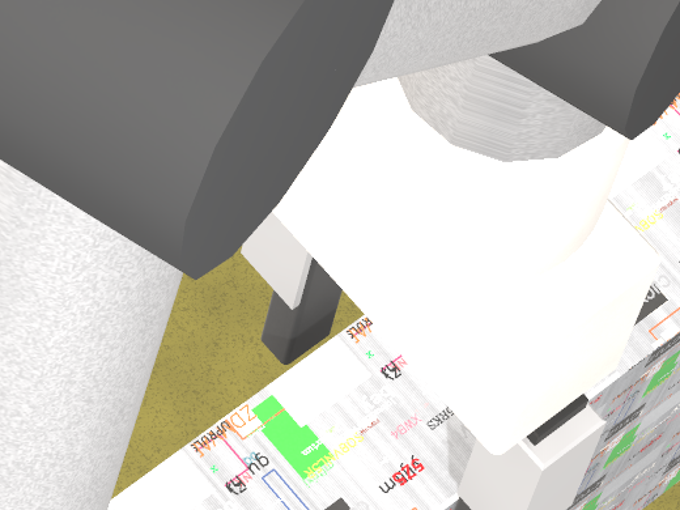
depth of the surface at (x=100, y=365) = 92 cm
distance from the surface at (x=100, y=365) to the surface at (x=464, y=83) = 23 cm
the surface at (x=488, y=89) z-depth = 114 cm
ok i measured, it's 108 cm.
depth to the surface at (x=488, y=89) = 108 cm
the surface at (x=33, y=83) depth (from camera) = 81 cm
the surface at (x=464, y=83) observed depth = 108 cm
